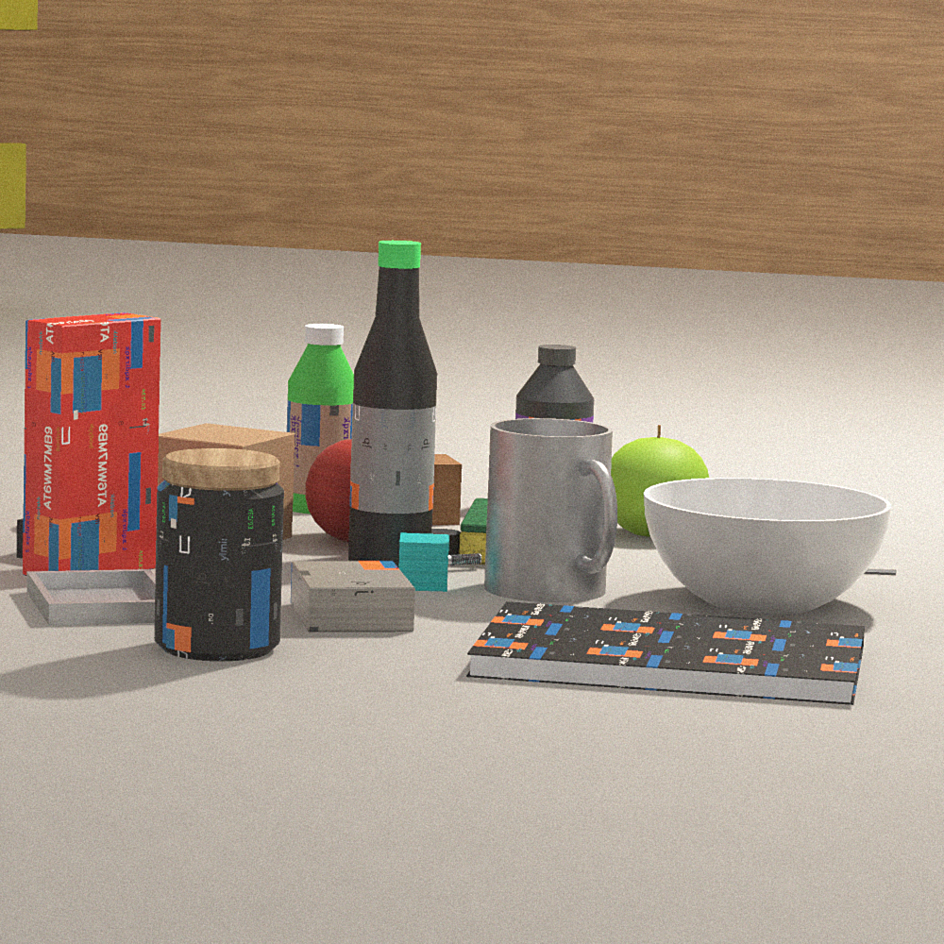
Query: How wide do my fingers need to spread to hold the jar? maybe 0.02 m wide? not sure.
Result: 0.08 m
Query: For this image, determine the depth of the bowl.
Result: 2.04 m
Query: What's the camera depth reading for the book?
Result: 1.89 m
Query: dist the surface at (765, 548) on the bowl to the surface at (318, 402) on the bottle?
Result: 0.48 m
